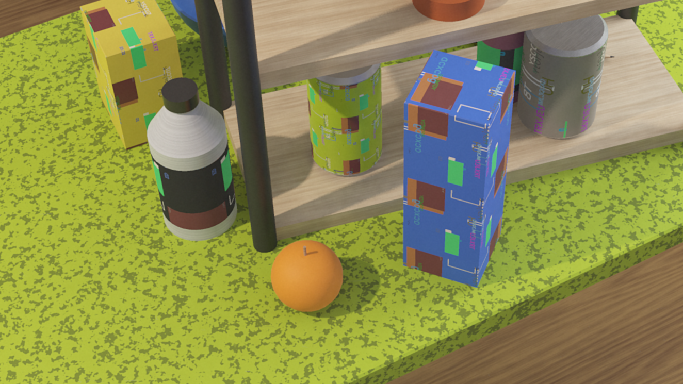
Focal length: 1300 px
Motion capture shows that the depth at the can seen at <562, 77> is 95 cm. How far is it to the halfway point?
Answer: 47.5 cm
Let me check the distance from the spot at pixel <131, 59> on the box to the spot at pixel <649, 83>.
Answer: 41.1 cm
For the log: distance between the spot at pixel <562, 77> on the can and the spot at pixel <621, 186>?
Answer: 10.2 cm
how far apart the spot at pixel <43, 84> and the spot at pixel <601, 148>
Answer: 45.9 cm
